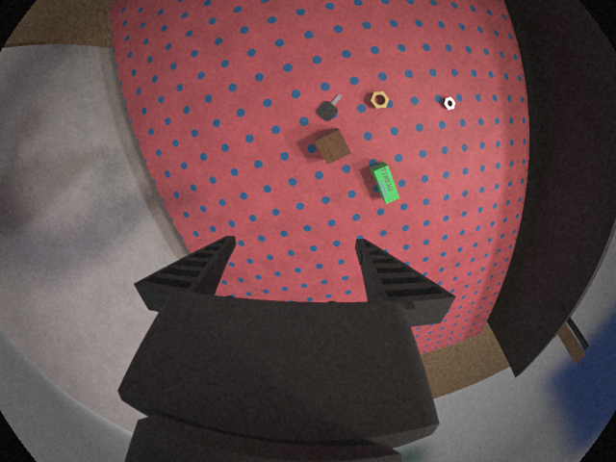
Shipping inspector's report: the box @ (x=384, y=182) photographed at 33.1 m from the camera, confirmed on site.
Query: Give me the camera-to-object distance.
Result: It looks closer to 33.1 cm, so I'd double-check that 33.1 m.
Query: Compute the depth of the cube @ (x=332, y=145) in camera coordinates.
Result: Close to 29.7 cm.
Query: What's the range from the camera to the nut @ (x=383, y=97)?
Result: Approximately 28.1 cm.
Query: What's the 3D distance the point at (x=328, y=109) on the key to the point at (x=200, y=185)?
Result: About 26.1 cm.
